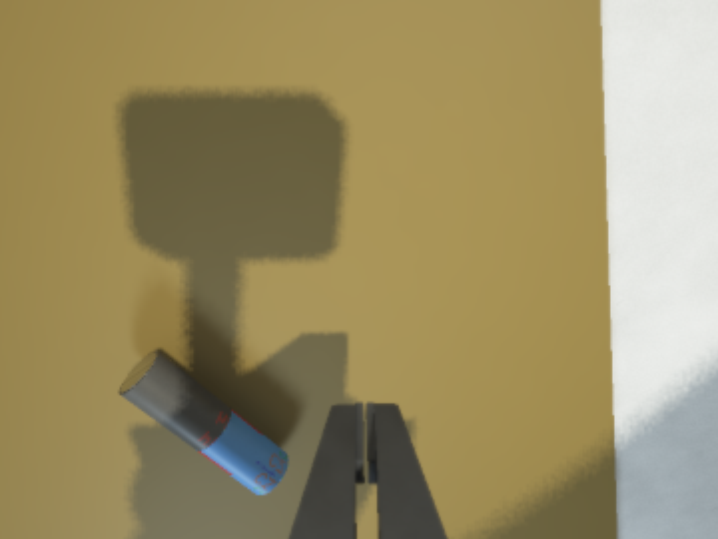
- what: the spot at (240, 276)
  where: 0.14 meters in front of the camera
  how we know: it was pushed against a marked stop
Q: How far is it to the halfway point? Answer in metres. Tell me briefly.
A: That comes to 0.07 meters.
